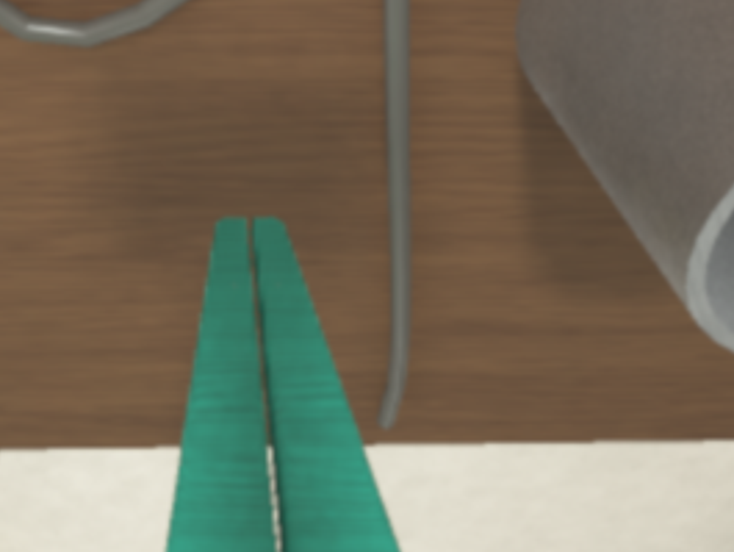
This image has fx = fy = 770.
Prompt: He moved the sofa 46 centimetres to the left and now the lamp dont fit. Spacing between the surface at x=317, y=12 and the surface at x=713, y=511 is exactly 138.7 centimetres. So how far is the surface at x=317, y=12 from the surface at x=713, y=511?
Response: 138.7 centimetres

